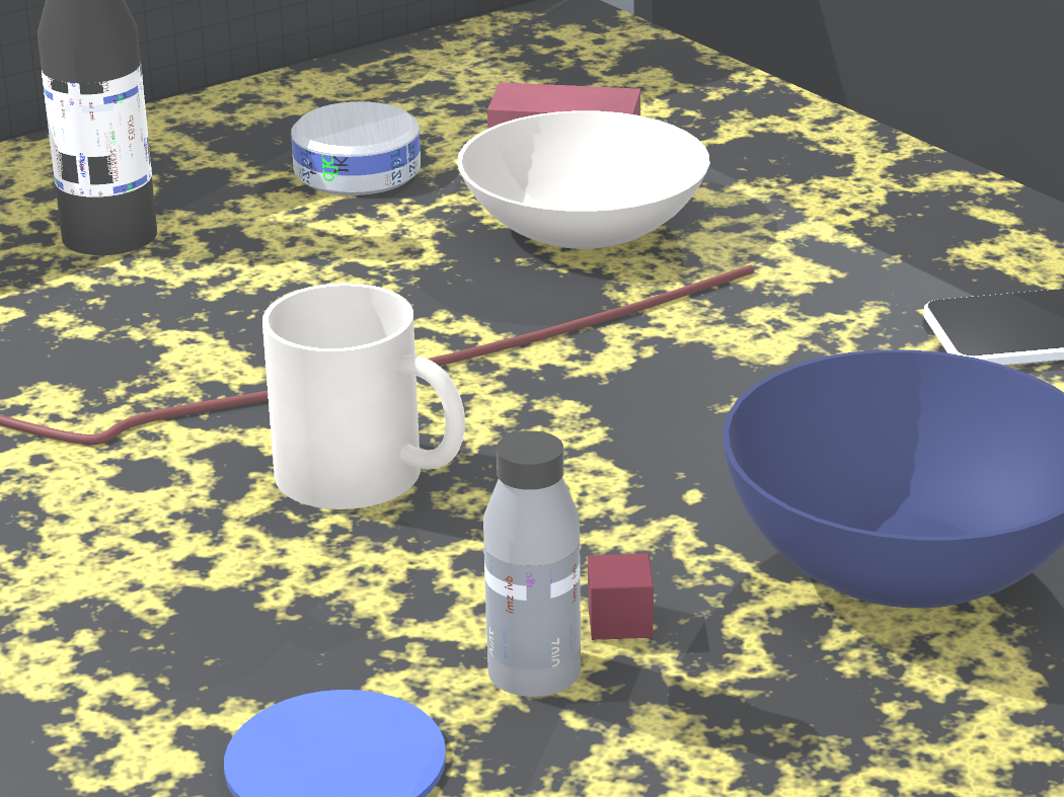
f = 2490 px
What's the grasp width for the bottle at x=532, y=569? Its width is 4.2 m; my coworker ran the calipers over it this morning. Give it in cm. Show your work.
4.2 m can't be right, so I'll go by the picture.
Depth ≈ 112.1 cm
Edge pixels: (485, 564), (579, 562)
Size in pixels = sqrt((579 - 485)^2 + (564 - 562)^2) = 94 px
Actual size = depth * size in pixels / focal length = 112.1 * 94 / 2490 = 4.2 cm
